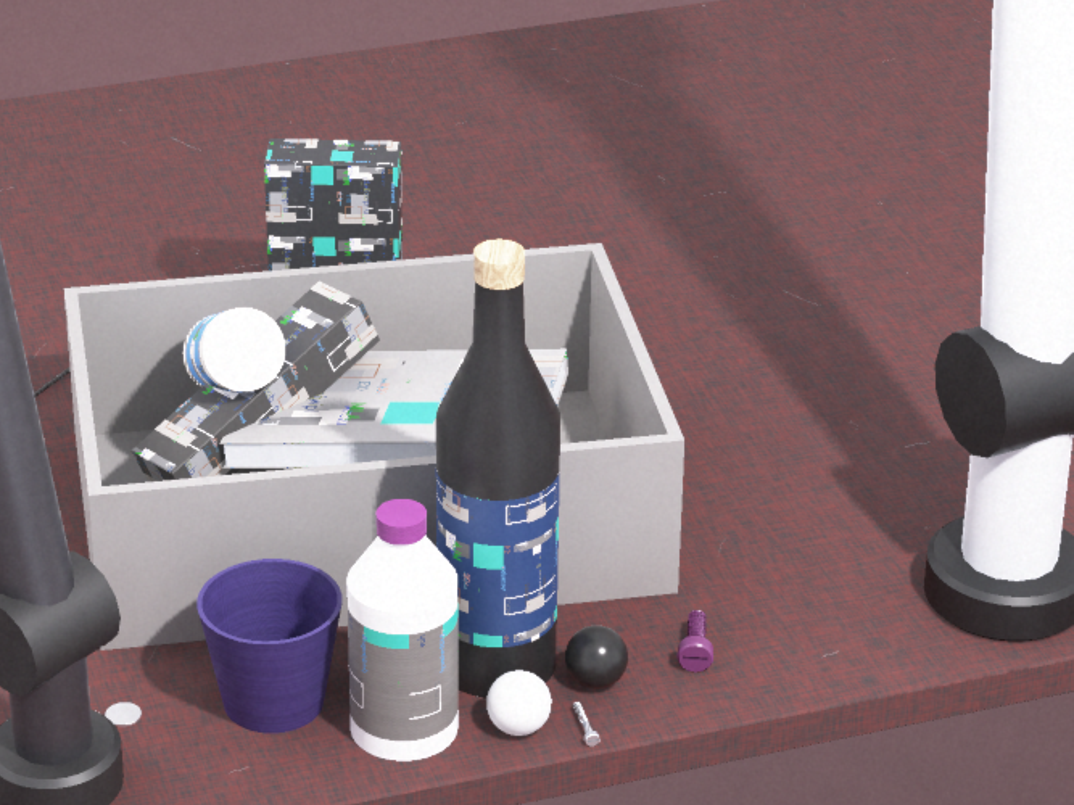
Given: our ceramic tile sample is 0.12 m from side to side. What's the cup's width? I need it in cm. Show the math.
Distance ≈ 190.2 cm
Edges: (211, 661), (337, 627)
Size in pixels = √((337 − 211)² + (661 − 627)²) = 131 px
Focal length ≈ 3120 px
Real size = distance × size in pixels ÷ focal length = 190.2 × 131 ÷ 3120 = 8.0 cm
